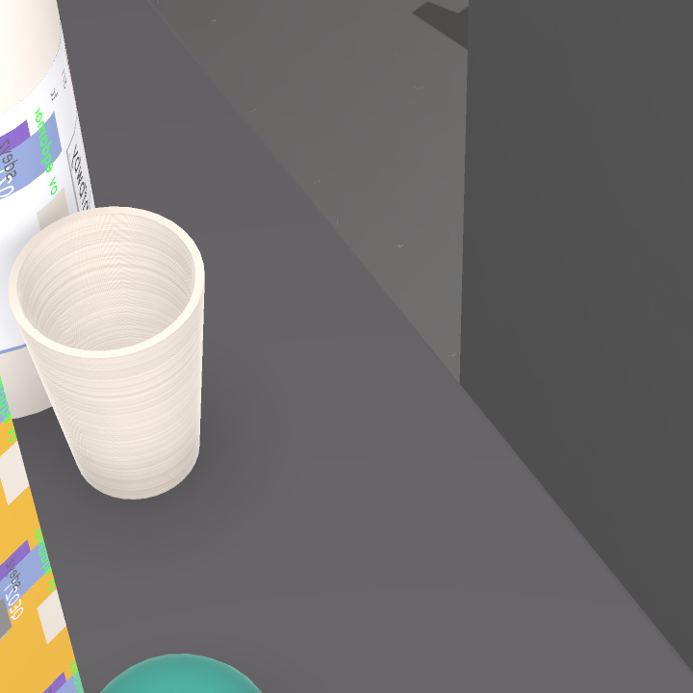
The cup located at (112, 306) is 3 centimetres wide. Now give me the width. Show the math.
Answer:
True size = 3.0 cm (your figure)
There's nothing to calculate: the width is 3.0 cm.
